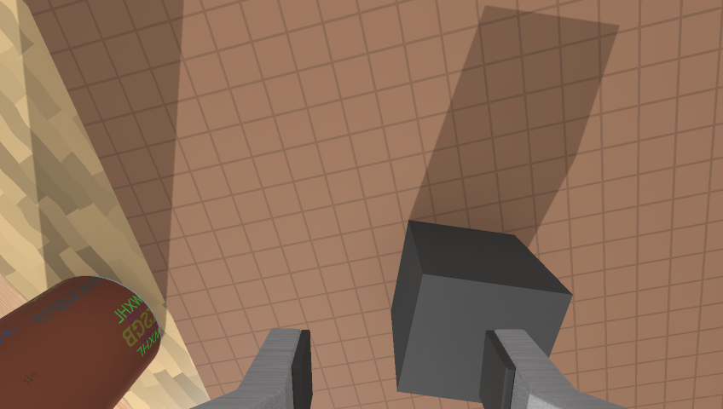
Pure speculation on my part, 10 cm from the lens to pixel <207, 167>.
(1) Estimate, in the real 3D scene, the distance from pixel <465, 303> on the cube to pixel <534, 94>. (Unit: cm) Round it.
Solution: 10
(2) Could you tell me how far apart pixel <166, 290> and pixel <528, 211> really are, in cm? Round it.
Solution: 19
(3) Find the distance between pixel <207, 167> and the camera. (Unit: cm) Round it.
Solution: 17
